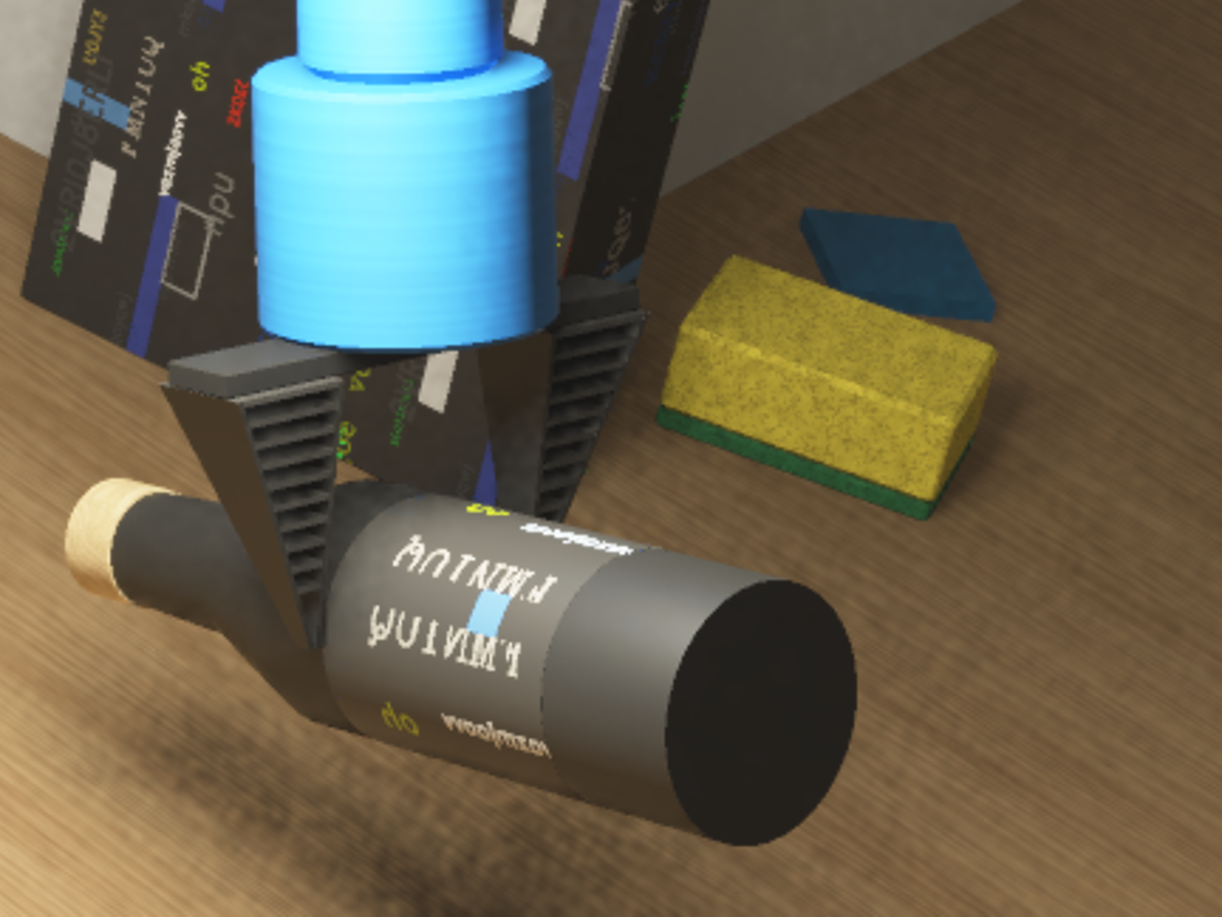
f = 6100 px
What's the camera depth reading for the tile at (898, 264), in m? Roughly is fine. Around 1.9 m.
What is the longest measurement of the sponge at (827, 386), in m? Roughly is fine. It's 0.1 m long.
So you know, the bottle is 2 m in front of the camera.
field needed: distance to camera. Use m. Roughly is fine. 2 m.
